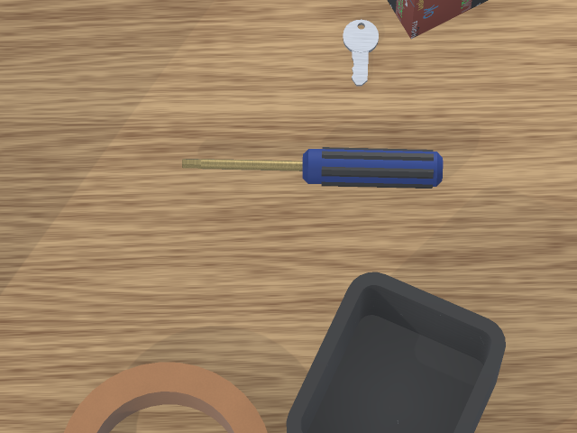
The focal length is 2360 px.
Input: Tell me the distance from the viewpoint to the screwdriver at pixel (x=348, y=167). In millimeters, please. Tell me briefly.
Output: The camera is separated from the screwdriver at pixel (x=348, y=167) by 1221 millimeters.
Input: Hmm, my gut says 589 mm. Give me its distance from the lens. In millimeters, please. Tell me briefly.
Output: Measured from the camera, the screwdriver at pixel (x=348, y=167) is 1221 millimeters away.
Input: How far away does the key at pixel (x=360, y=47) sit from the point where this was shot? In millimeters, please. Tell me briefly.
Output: The depth of the key at pixel (x=360, y=47) is 1261 millimeters.
